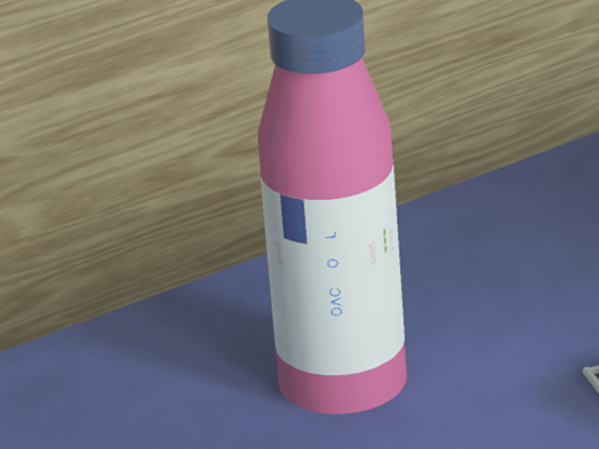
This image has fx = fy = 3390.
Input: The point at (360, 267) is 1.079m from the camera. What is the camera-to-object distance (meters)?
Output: 1.079m.
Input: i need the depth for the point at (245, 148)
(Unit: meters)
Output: 1.591m.
